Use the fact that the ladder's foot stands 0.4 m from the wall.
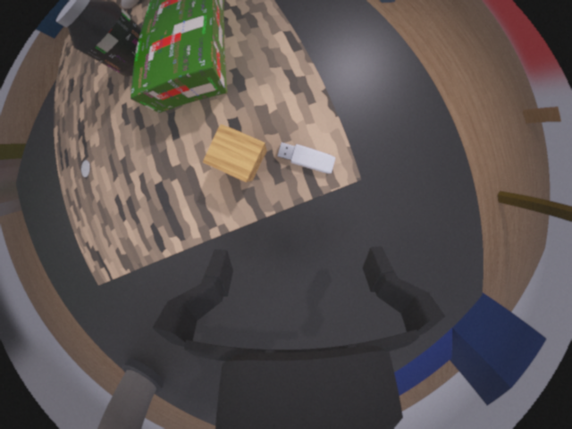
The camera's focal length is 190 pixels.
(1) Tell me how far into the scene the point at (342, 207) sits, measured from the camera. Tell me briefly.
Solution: Roughly 0.174 m.
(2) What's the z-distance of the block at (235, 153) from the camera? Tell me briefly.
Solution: Looks like 0.118 m.
